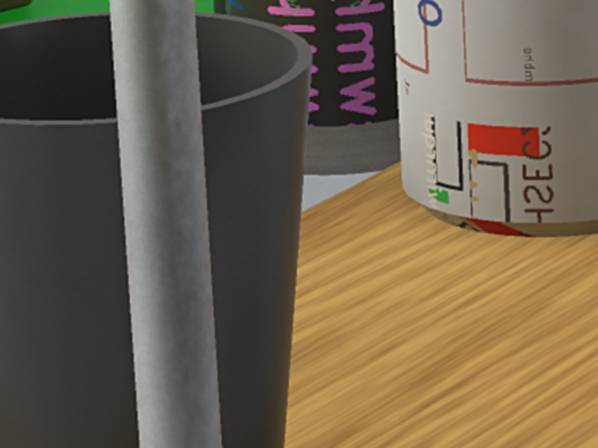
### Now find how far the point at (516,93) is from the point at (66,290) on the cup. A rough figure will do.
27 centimetres

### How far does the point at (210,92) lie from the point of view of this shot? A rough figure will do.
88 centimetres

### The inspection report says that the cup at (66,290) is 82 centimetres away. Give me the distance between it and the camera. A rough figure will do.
82 centimetres

